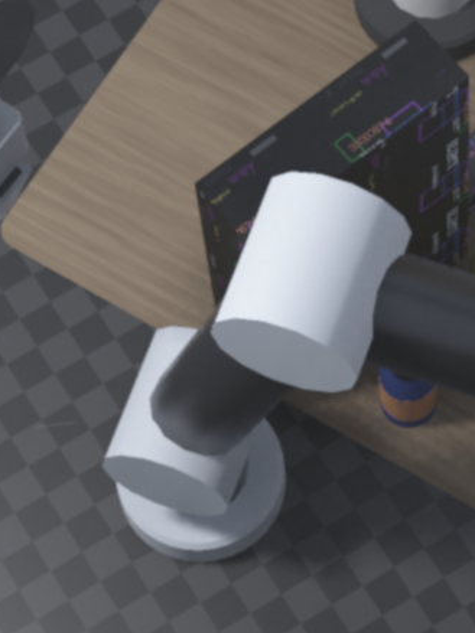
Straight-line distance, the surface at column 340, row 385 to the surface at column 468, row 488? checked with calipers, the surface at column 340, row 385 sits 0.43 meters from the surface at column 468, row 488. It's 0.43 meters.
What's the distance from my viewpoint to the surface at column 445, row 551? Depth: 2.33 meters.
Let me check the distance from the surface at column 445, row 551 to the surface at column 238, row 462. I get 0.19 meters.
